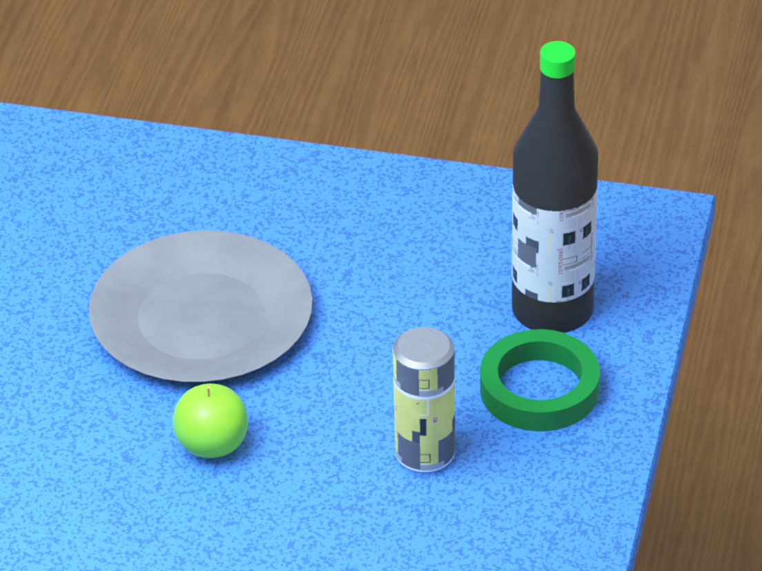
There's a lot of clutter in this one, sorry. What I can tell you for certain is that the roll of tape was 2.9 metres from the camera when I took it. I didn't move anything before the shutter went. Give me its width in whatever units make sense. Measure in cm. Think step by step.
Distance = 290.0 cm, as given
Opposite edges: (480, 380), (599, 380)
Size in pixels = 599 - 480 = 119 px
Focal length: about 3530 px
Real size = distance * size in pixels / focal length = 290.0 * 119 / 3530 = 9.8 cm
